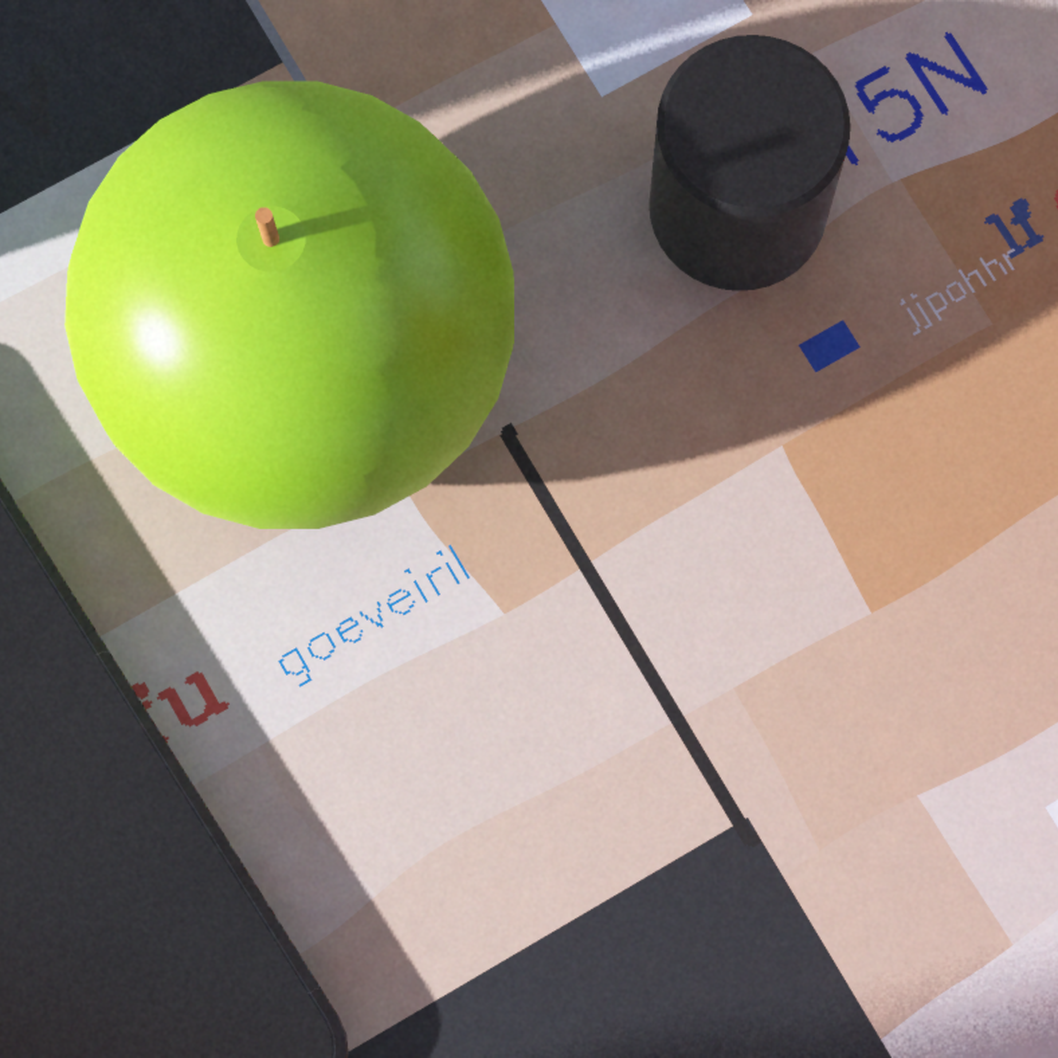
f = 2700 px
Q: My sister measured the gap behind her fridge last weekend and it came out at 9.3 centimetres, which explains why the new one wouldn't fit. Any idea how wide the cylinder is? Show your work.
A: Depth ≈ 42.9 cm
Edges: (654, 153), (839, 172)
Apparent span = √((839 − 654)² + (172 − 153)²) = 186 px
True span = depth × apparent span / focal length = 42.9 × 186 / 2700 = 3.0 cm
